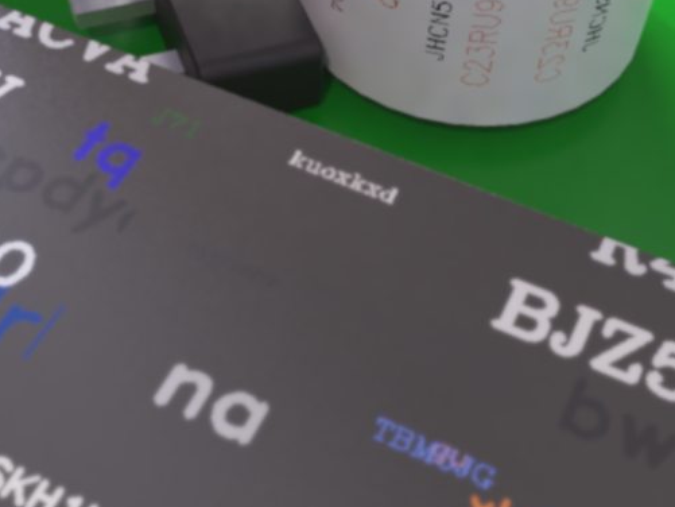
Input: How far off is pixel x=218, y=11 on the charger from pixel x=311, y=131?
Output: The distance from pixel x=218, y=11 on the charger to pixel x=311, y=131 is 11 cm.
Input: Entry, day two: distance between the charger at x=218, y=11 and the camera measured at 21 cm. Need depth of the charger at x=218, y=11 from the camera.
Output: The range from the camera to the charger at x=218, y=11 is 21 cm.
